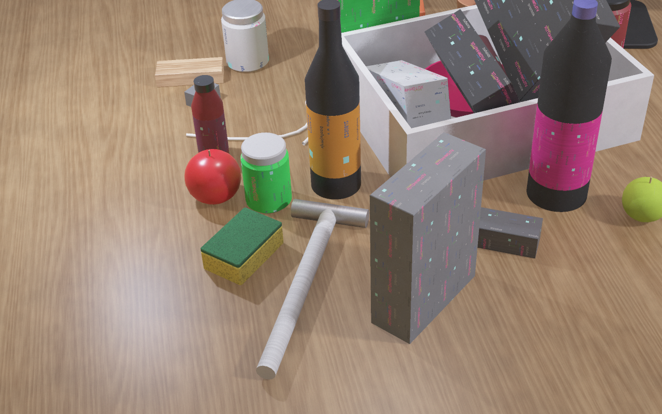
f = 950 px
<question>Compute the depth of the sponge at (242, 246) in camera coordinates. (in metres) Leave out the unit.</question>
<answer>1.28</answer>
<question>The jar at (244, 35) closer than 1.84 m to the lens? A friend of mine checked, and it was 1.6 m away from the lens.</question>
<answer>yep</answer>
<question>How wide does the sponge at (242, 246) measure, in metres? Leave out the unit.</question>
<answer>0.07</answer>
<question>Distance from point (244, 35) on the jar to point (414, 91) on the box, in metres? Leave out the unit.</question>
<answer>0.39</answer>
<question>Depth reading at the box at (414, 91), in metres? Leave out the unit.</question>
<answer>1.34</answer>
